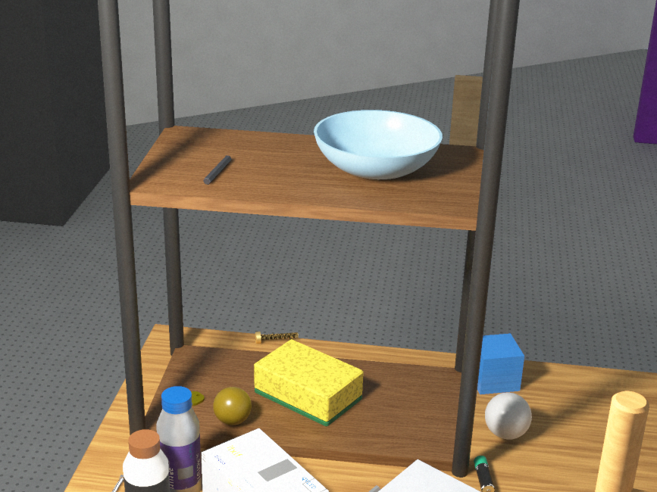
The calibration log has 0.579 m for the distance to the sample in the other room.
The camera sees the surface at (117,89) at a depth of 1.012 m.
